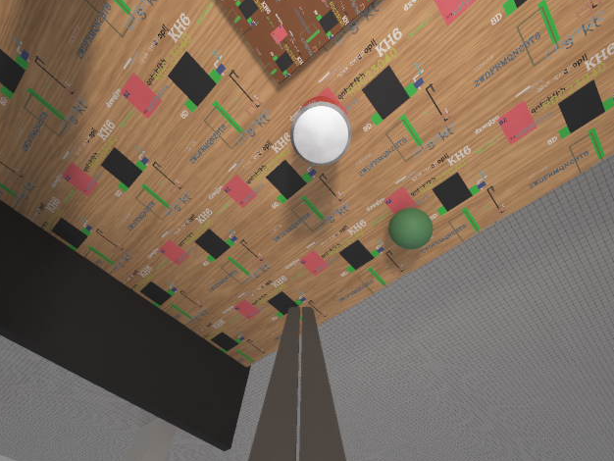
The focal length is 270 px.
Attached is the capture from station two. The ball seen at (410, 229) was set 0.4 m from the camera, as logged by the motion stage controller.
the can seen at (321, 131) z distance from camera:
0.283 m.
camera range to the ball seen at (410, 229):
0.4 m.
